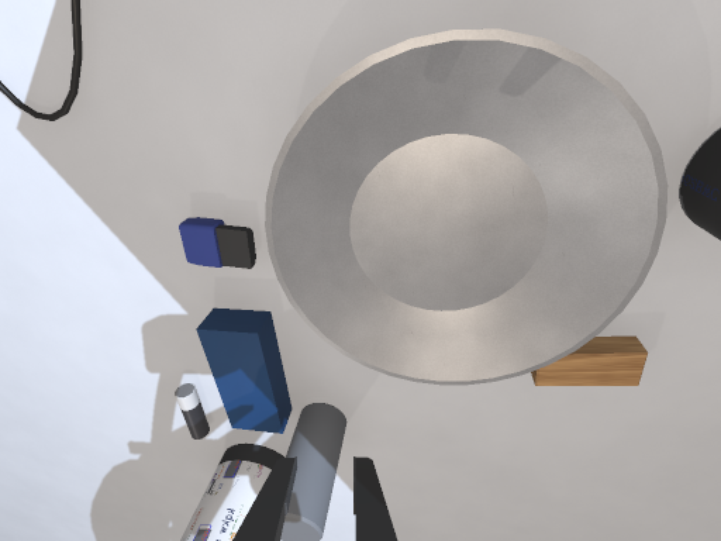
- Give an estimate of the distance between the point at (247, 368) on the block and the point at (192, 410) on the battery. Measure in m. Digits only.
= 0.086
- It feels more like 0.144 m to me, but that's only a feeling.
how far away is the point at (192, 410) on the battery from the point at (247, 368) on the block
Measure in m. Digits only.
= 0.086
